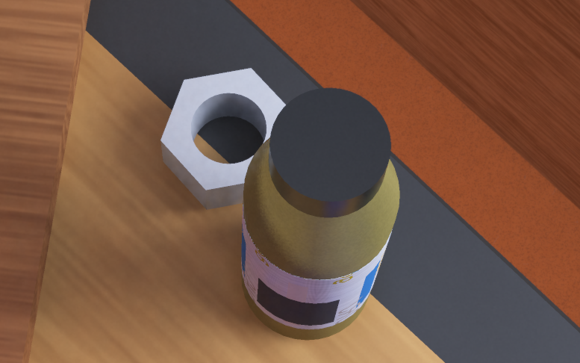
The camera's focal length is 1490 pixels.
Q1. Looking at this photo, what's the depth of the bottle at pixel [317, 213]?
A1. About 0.373 m.

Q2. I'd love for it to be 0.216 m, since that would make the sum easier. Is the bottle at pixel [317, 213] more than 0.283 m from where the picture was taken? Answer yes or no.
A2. Yes.

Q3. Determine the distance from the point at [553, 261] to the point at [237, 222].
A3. About 0.88 m.

